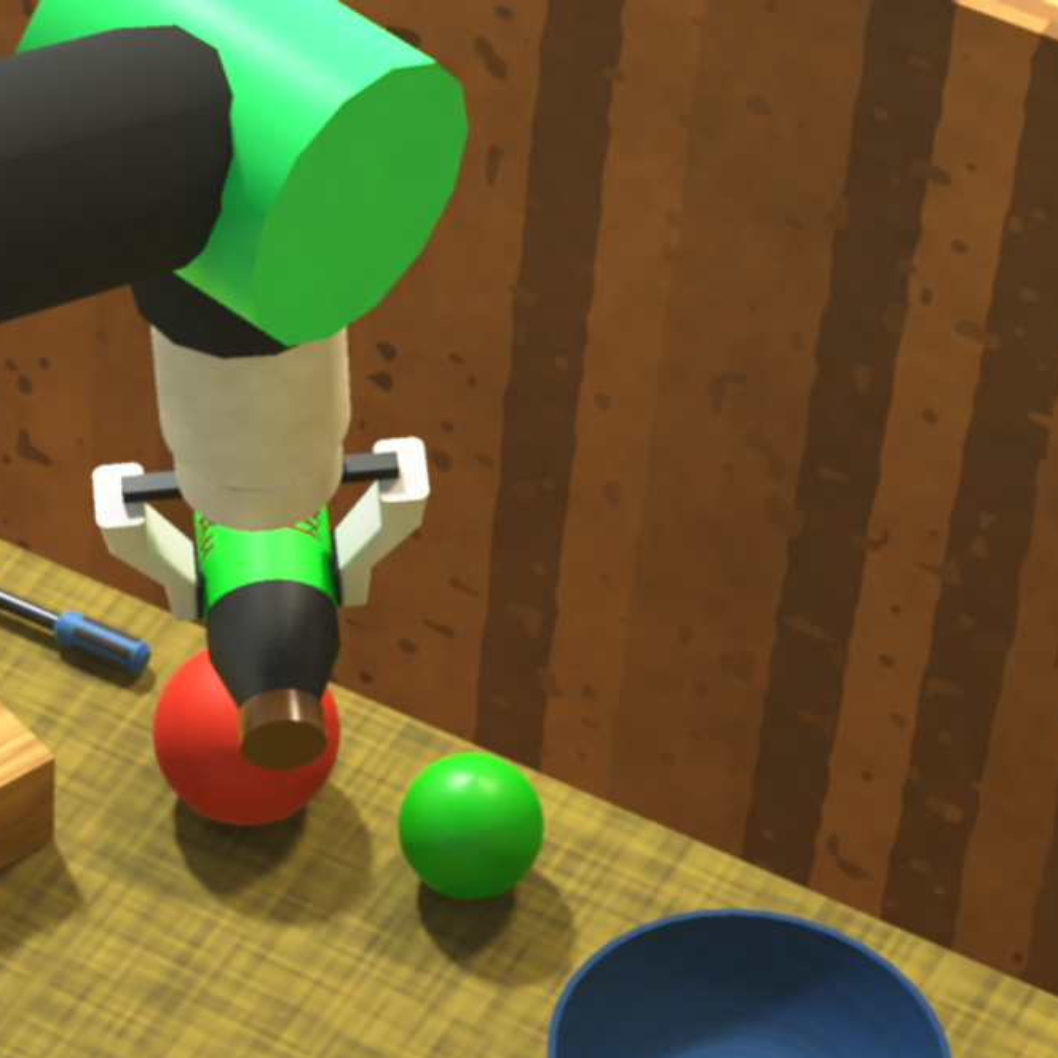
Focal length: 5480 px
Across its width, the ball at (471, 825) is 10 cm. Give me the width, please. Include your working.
Real span = 10.0 cm (your figure)
Answer: 10.0 cm
